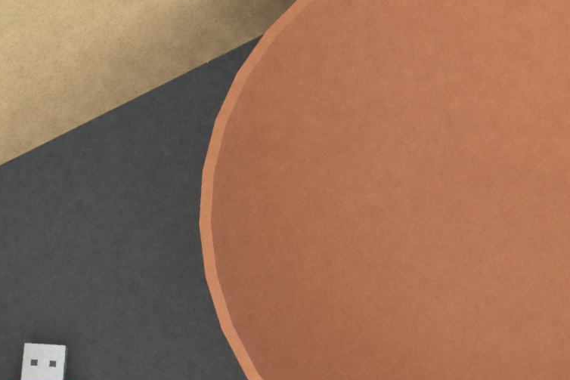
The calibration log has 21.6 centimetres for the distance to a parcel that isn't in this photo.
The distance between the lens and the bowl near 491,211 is 66.6 centimetres.
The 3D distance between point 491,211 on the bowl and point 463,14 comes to 5.7 centimetres.
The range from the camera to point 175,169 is 67.4 centimetres.
